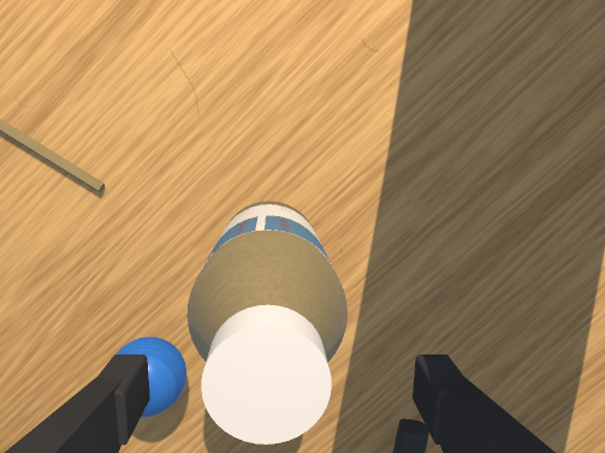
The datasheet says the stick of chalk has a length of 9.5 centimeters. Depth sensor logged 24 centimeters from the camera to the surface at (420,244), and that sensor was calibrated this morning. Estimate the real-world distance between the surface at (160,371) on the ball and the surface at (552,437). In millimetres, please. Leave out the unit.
237
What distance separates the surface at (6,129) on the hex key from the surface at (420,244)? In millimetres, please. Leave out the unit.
220
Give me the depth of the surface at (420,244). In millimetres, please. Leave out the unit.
240
